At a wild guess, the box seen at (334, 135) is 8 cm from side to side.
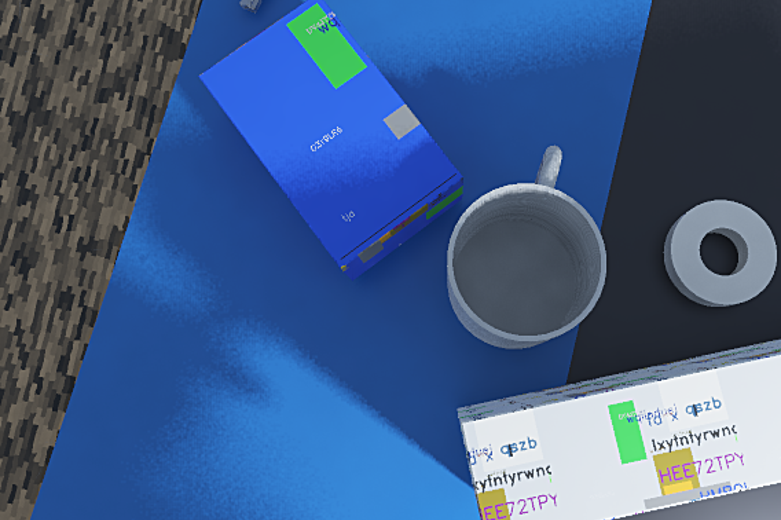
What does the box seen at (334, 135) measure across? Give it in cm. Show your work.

Distance from the camera ~ 52.8 cm
Edges: (275, 178), (393, 90)
Span in pixels = sqrt((393 - 275)**2 + (178 - 90)**2) = 147 px
Focal length ~ 850 px
Physical span = distance from the camera * span in pixels / focal length = 52.8 * 147 / 850 = 9.1 cm
